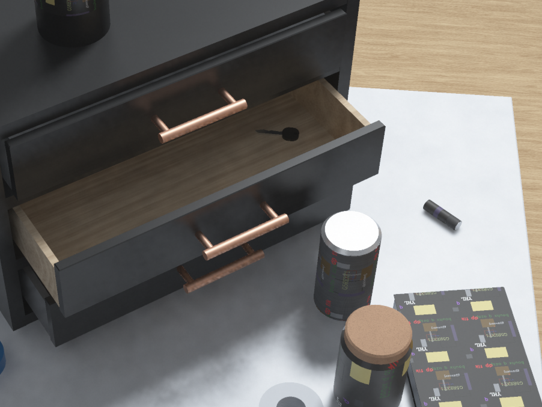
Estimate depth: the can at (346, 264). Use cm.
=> 132cm.
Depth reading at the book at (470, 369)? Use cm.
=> 133cm.
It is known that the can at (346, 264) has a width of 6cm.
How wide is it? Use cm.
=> 6cm.
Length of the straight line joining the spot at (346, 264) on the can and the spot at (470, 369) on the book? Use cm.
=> 16cm.
